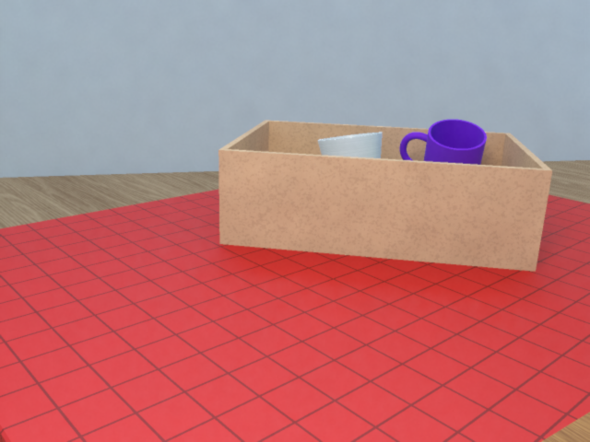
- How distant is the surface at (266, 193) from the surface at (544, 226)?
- Somewhere around 41.7 centimeters.
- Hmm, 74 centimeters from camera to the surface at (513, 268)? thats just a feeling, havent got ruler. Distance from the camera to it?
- I'd say 68.3 centimeters.
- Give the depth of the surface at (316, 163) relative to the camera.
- I'd say 68.4 centimeters.
